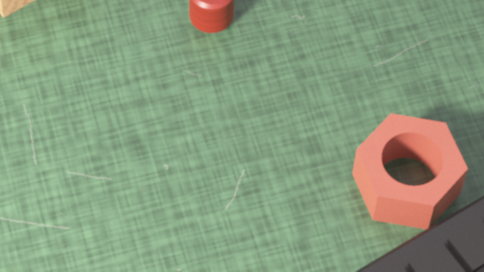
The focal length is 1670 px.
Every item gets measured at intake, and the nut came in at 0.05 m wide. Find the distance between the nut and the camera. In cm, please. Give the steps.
Physical size ≈ 5.0 cm (as stated)
Edges: (354, 162), (463, 180)
Apparent size = √((463 - 354)² + (180 - 162)²) = 110 px
Depth = focal length · physical size / apparent size = 1670 · 5.0 / 110 = 75.9 cm
